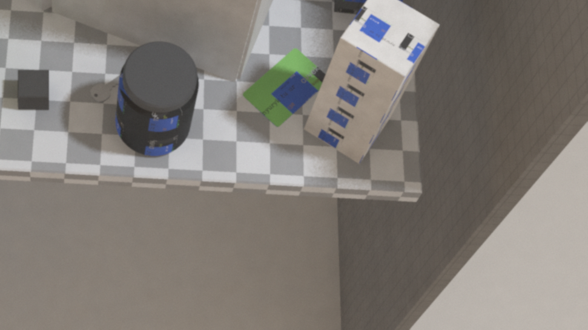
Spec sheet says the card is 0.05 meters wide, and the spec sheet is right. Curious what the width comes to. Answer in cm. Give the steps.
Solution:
Real size ≈ 5.0 cm (your figure)
There's nothing to calculate: the width is 5.0 cm.
